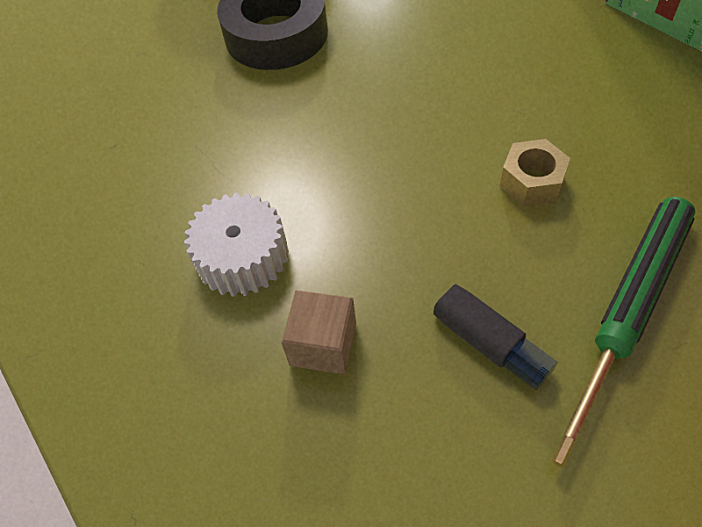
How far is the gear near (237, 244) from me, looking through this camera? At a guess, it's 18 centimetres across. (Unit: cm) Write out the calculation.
Actual span ≈ 3.9 cm
Opposite edges: (190, 258), (283, 230)
Apparent span = √((283 - 190)² + (258 - 230)²) = 97 px
Focal length ≈ 680 px
Depth = focal length × actual span / apparent span = 680 × 3.9 / 97 = 27.3 cm
